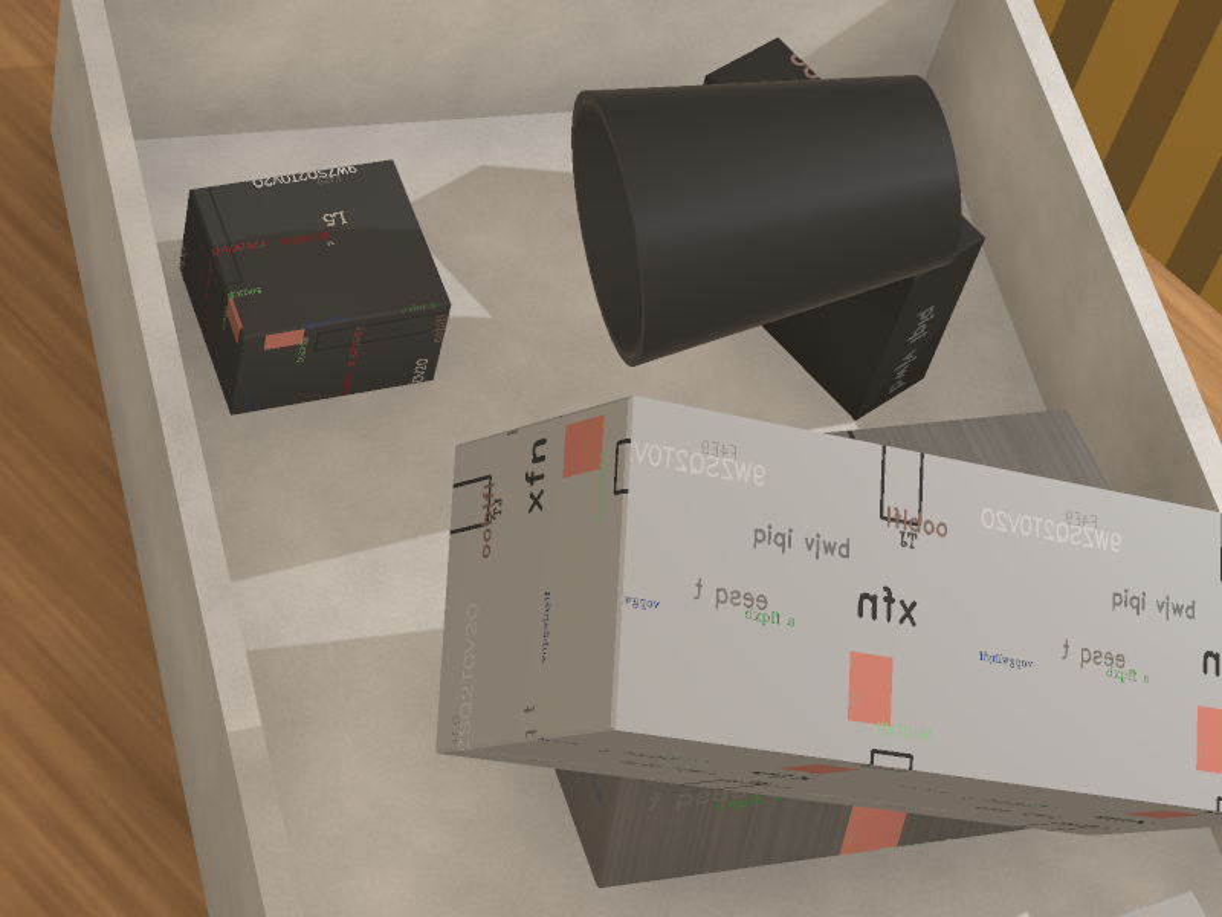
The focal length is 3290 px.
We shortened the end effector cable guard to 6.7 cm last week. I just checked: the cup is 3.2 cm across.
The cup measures 3.2 cm across.
